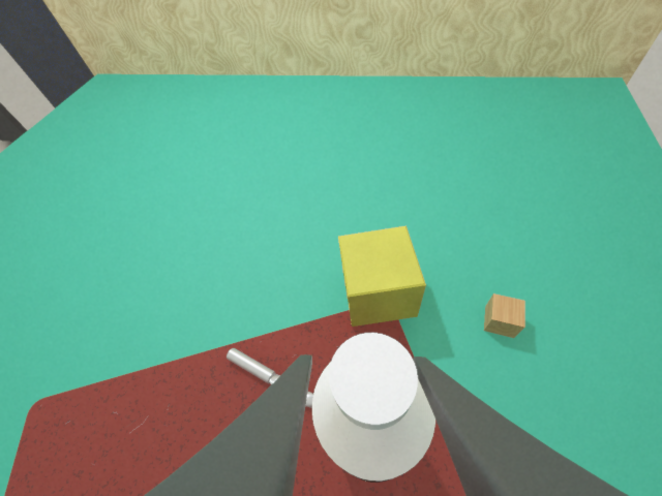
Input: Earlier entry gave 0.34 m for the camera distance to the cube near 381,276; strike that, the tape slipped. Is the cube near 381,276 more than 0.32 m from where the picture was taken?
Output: No.
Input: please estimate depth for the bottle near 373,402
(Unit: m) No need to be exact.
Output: 0.11
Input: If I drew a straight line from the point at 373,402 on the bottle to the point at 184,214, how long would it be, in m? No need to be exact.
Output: 0.38
